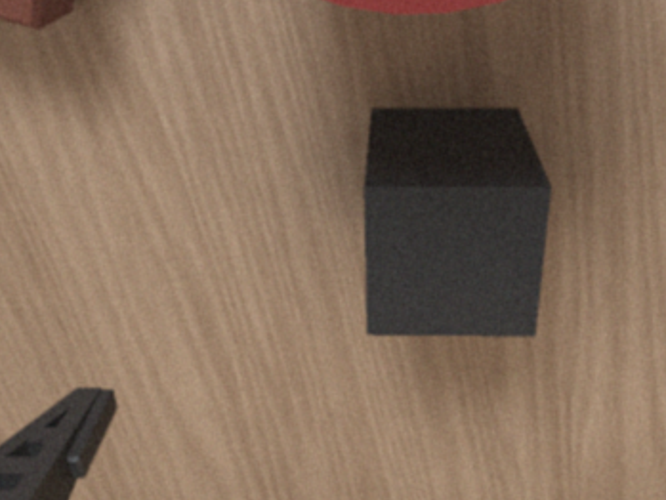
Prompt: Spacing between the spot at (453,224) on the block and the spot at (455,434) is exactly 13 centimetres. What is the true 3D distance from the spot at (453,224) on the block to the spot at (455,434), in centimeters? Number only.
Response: 13

